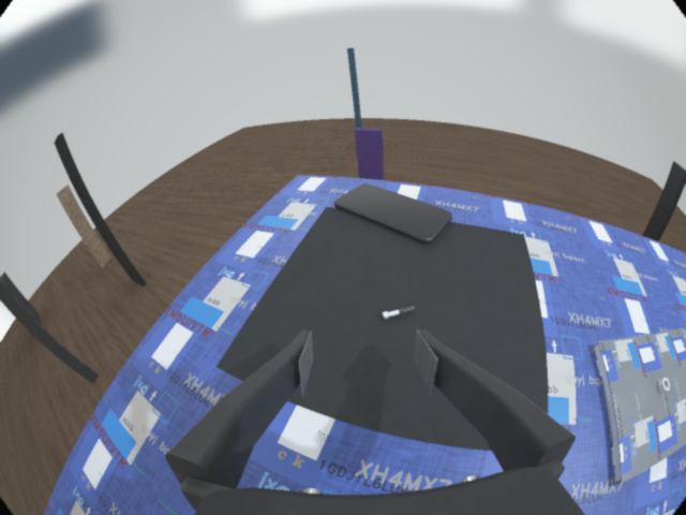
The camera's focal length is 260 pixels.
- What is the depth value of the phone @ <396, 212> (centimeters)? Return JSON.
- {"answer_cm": 30.7}
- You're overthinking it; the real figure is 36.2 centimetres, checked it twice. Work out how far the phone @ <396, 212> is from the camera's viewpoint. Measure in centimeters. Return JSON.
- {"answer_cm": 36.2}
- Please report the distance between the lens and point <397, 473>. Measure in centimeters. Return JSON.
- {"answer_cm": 14.1}
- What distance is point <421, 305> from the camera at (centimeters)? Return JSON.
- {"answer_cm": 25.3}
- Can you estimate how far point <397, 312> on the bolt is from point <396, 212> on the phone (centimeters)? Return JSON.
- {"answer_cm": 16.8}
